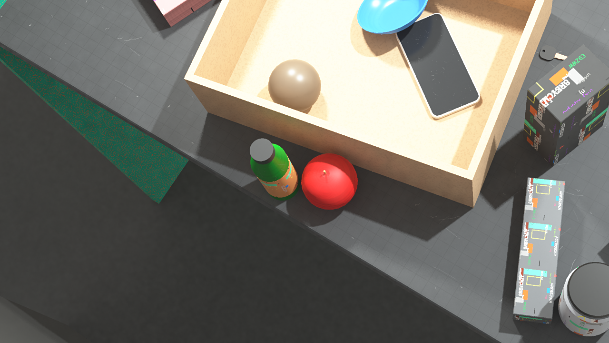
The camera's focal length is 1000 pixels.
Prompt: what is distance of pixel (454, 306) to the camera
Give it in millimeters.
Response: Around 1288 mm

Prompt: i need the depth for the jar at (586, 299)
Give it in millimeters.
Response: Around 1143 mm

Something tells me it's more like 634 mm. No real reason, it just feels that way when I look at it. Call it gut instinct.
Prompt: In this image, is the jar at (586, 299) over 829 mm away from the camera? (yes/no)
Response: Yes

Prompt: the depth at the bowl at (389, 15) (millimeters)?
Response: Around 1419 mm

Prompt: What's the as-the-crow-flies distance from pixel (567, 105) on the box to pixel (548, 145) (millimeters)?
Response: Around 106 mm

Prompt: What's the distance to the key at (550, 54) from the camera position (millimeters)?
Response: Around 1369 mm

